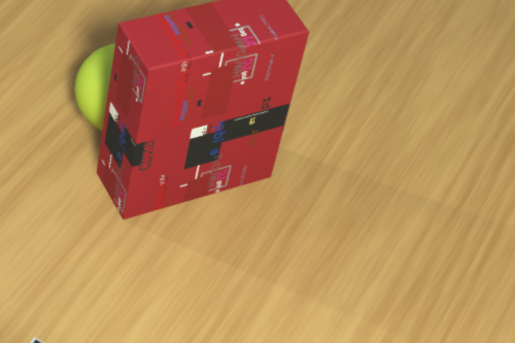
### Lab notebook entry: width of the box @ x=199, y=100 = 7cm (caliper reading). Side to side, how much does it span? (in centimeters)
7cm

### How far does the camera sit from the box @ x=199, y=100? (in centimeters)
53.5cm

